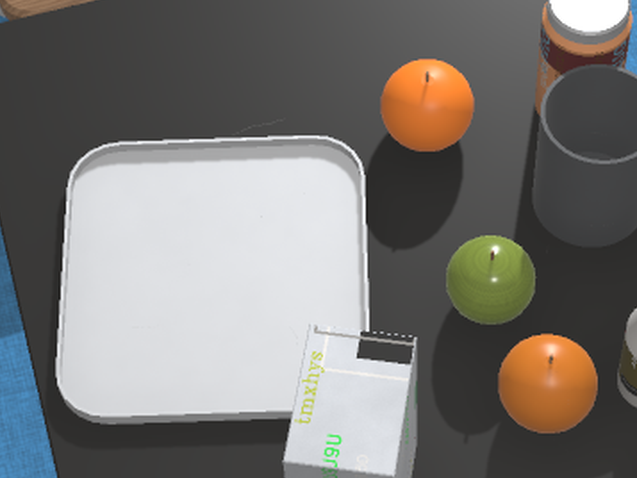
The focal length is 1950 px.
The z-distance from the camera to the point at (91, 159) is 1.52 m.
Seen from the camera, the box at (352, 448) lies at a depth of 1.21 m.
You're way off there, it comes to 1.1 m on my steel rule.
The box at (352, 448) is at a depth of 1.1 m.
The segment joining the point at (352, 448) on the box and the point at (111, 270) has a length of 0.3 m.
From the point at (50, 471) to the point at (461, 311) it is 1.01 m.
